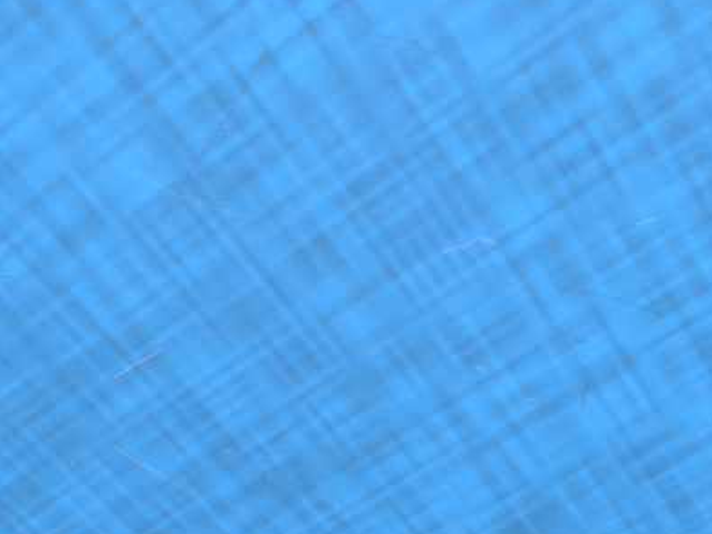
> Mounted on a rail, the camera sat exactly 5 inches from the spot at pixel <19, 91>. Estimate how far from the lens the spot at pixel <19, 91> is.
5 inches
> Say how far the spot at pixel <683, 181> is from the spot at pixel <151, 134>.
3 inches
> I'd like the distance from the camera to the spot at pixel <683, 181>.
6 inches
